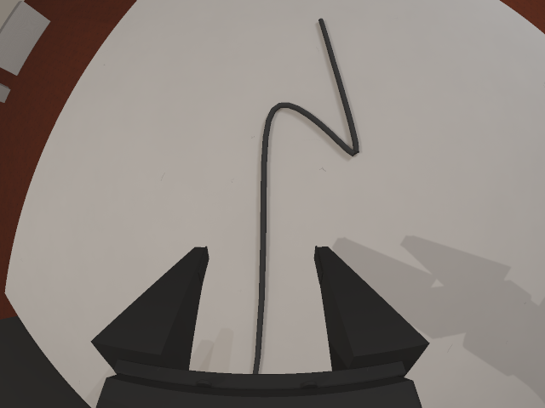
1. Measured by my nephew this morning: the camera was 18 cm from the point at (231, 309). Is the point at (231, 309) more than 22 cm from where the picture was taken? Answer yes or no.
No
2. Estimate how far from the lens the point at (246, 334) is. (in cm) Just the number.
18
